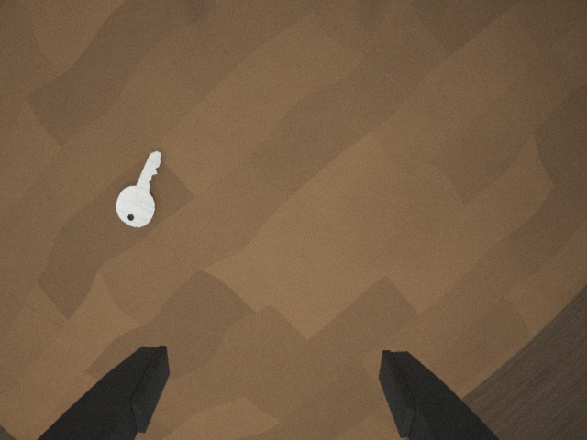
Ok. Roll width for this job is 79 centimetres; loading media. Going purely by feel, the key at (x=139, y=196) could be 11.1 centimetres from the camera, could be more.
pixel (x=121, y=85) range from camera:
19 centimetres.
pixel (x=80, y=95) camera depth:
19 centimetres.
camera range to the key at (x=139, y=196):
20.1 centimetres.
